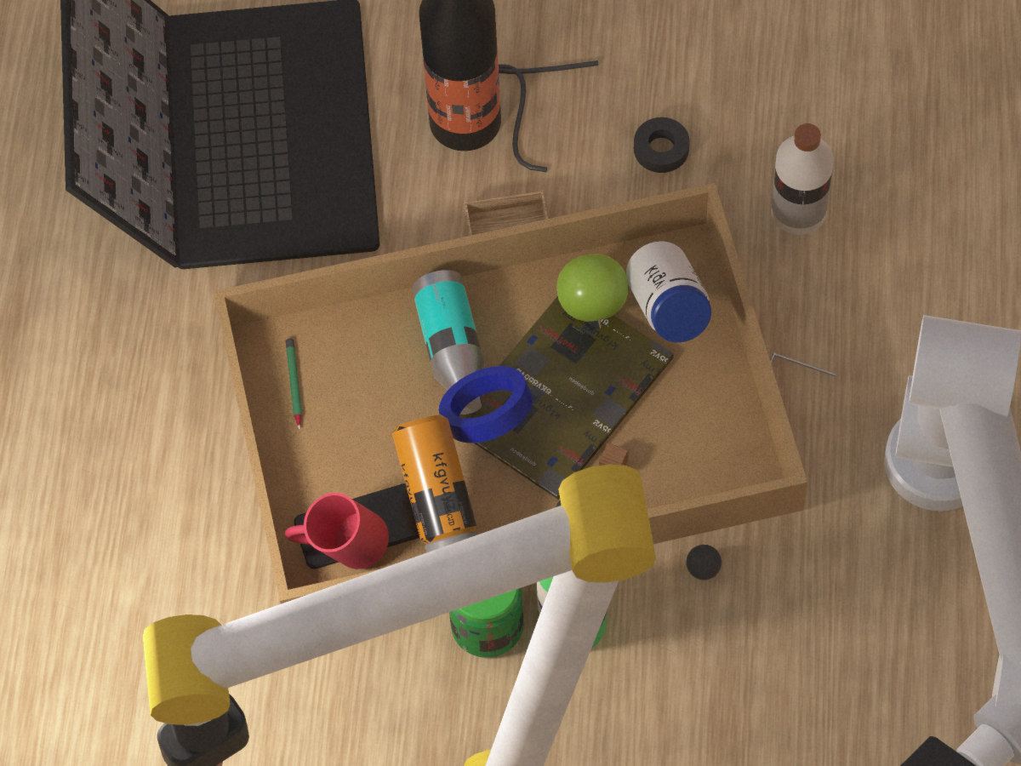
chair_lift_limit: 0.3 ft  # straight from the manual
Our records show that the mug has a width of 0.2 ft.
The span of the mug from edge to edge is 0.2 ft.
